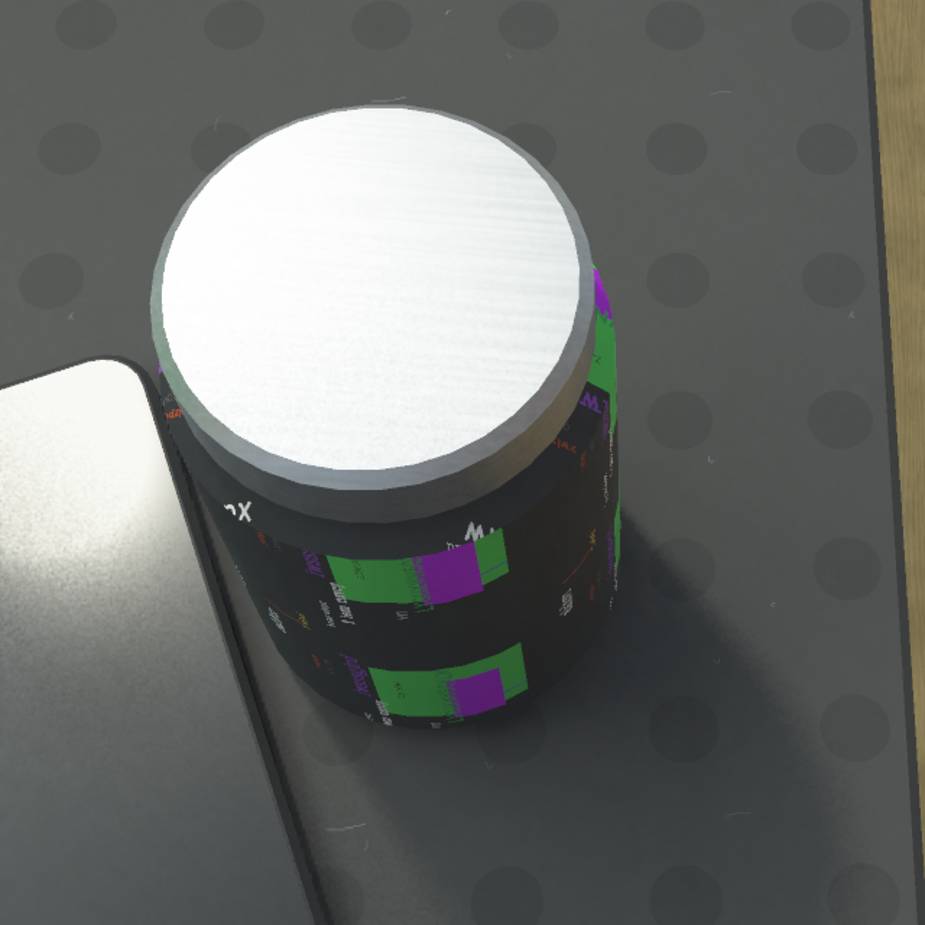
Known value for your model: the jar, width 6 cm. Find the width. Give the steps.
Real size ≈ 6.0 cm (your figure)
Answer: 6.0 cm
